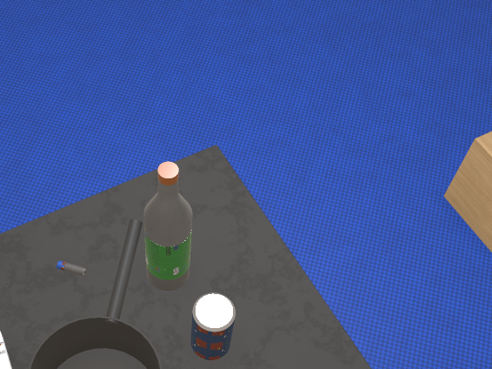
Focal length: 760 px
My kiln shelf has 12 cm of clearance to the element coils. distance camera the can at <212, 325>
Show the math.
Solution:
Physical size ≈ 6.3 cm
Edge pixels: (192, 323), (232, 330)
Size in the image = √((232 − 192)² + (330 − 323)²) = 41 px
Distance from the camera = focal length × physical size ÷ size in the image = 760 × 6.3 ÷ 41 = 116.8 cm
